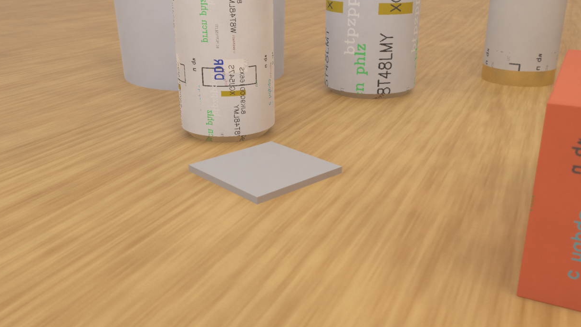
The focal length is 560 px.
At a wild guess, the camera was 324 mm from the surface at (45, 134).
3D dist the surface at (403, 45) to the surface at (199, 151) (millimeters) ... 211
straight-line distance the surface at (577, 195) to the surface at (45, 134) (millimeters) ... 346
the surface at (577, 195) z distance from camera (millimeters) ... 189
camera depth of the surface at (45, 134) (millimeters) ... 403
